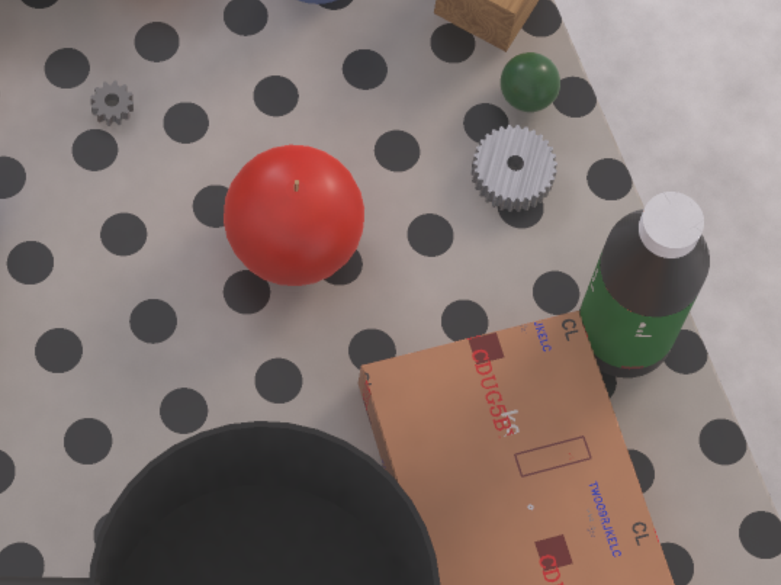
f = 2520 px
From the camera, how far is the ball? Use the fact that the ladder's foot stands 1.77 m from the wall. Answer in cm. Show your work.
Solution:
Actual size ~ 3.3 cm
Endpoints: (500, 82), (559, 82)
Size in pixels = 559 - 500 = 59 px
Distance = focal length * actual size / size in pixels = 2520 * 3.3 / 59 = 140.9 cm
